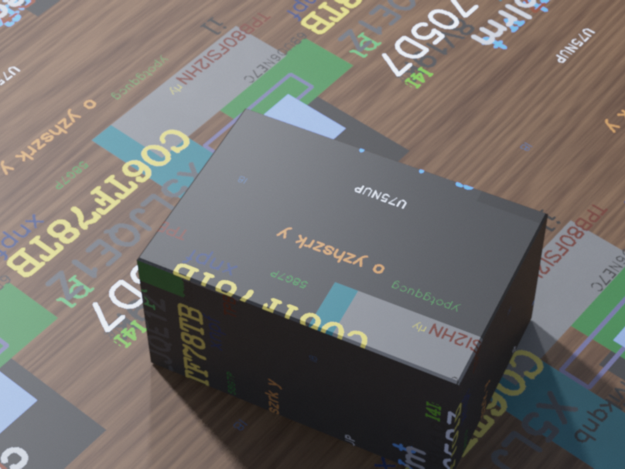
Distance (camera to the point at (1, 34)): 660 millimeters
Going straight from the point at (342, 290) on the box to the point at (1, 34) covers 229 millimeters.
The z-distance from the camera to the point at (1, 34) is 660 millimeters.
